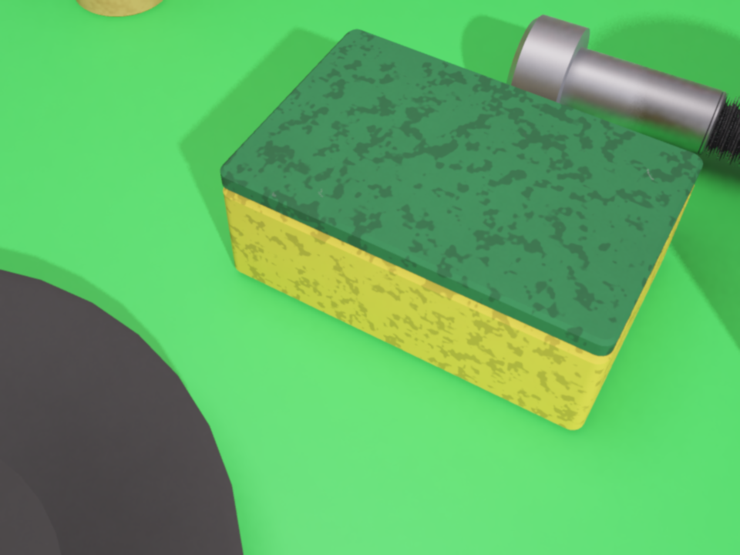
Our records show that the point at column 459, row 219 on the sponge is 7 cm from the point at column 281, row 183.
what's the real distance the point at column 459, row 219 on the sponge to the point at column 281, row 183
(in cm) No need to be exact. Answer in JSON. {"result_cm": 7}
